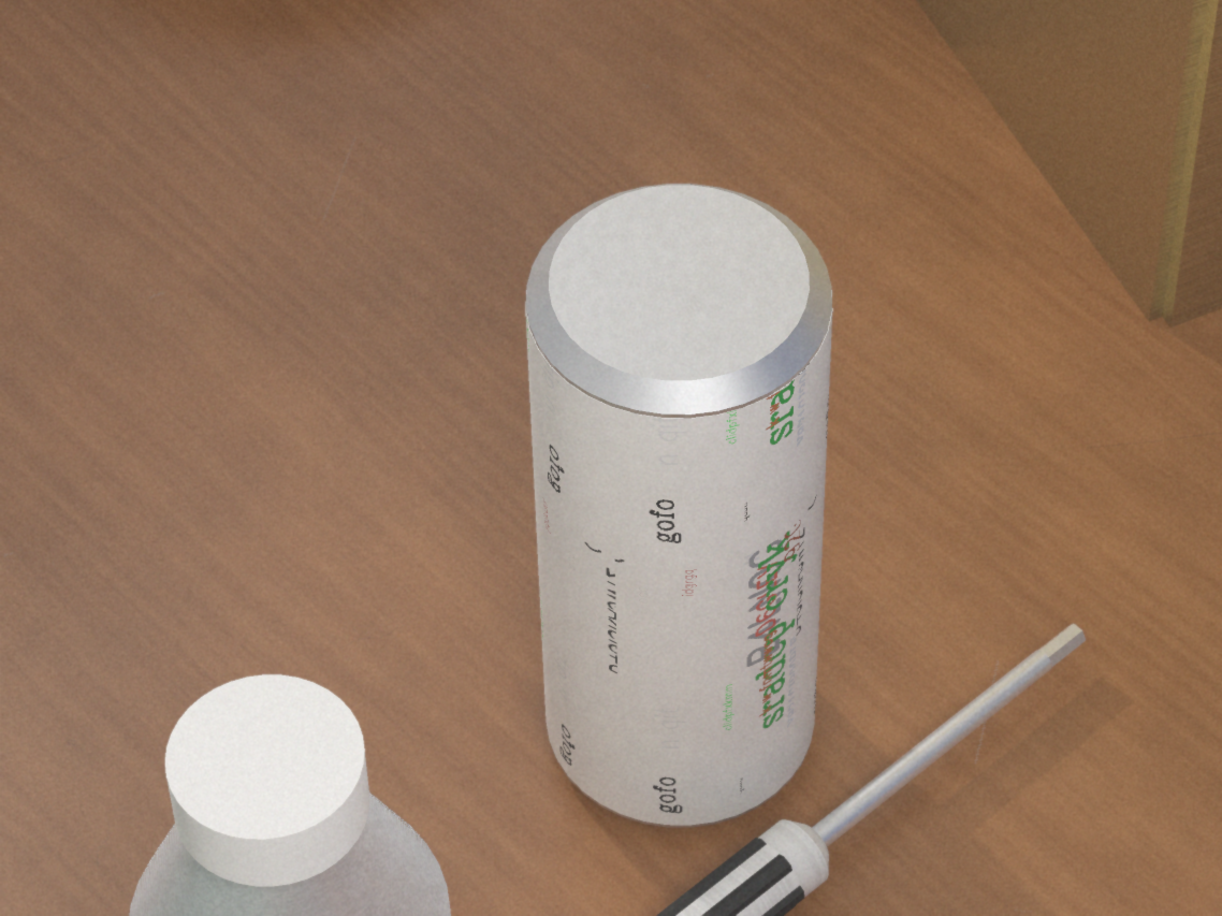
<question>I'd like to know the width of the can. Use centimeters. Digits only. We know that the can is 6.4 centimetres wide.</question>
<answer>6.4</answer>
